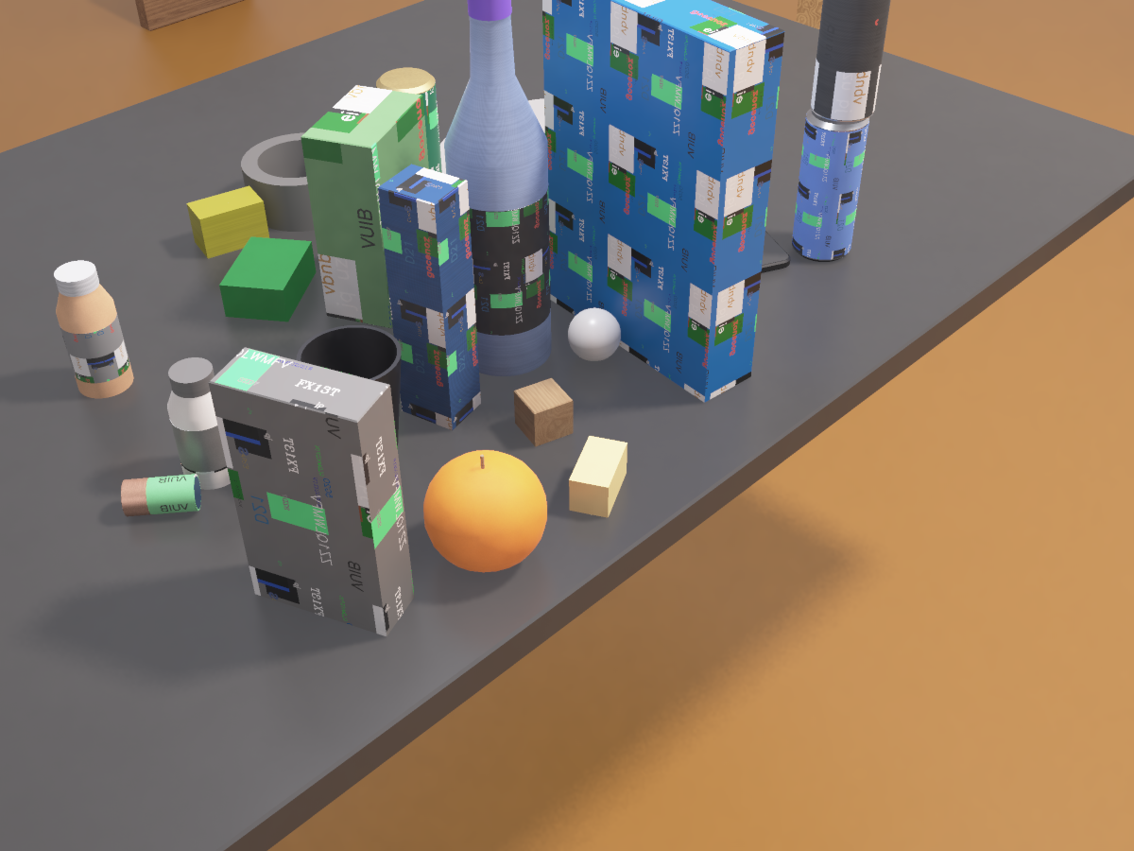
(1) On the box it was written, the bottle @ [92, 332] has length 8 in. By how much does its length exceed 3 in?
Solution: It works out to 5 in.
